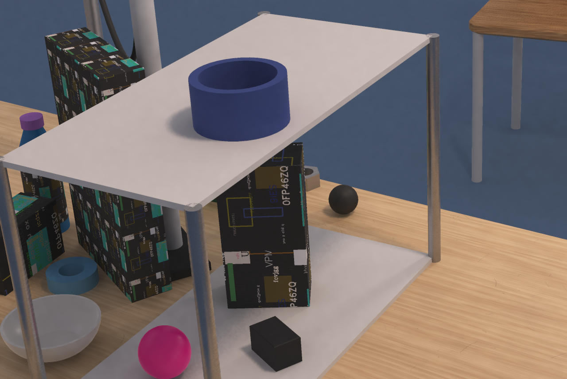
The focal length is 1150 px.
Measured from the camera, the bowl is 1.34 meters away.
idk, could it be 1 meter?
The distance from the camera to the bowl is 1.34 meters.
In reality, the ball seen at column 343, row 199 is 0.04 meters wide.
